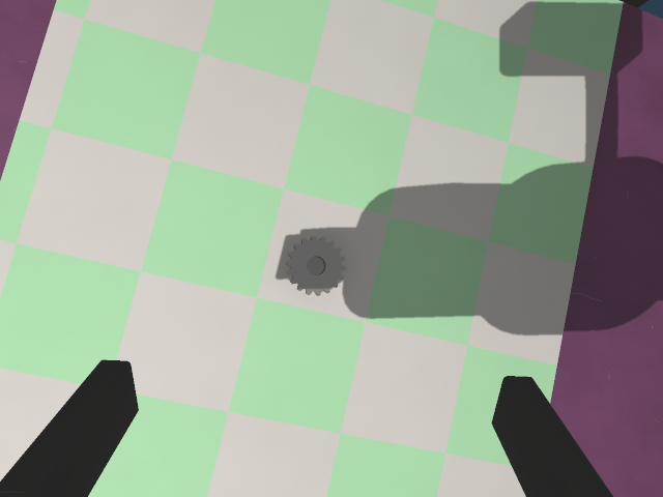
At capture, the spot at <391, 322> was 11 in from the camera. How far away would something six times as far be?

That comes to 66 in.

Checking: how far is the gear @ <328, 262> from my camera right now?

It's 10.4 in away.

